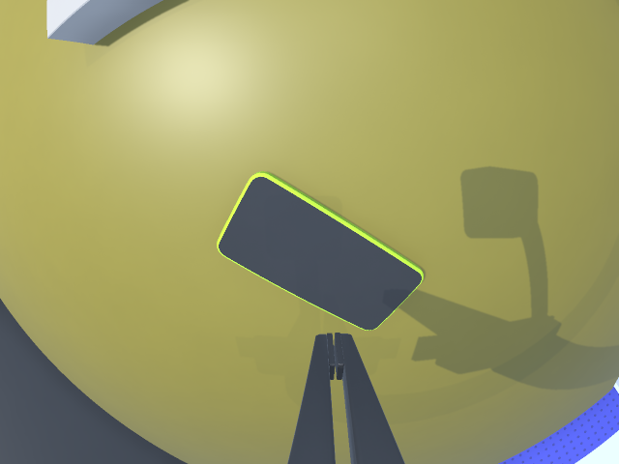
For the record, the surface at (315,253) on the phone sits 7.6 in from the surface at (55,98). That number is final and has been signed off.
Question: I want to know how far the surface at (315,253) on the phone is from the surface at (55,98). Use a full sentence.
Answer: The segment joining the surface at (315,253) on the phone and the surface at (55,98) has a length of 7.6 in.

